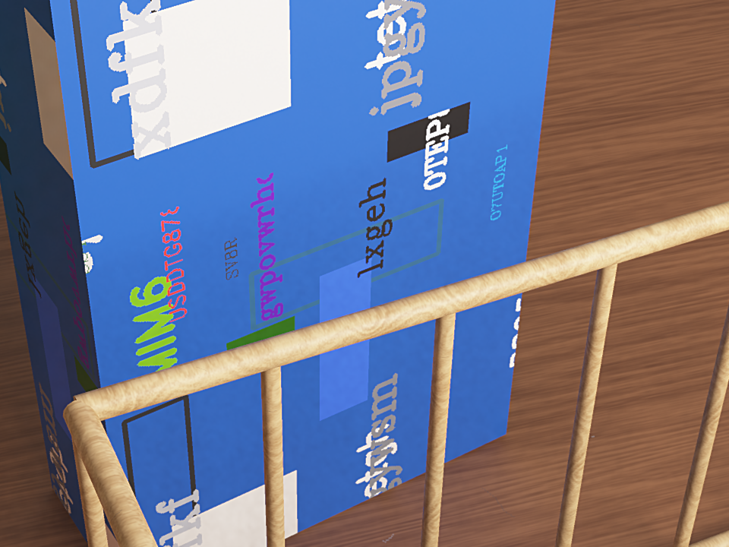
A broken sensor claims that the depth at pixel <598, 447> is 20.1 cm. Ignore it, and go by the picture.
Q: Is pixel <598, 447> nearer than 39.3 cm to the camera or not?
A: Nope.
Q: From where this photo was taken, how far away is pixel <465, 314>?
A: 48.5 cm.
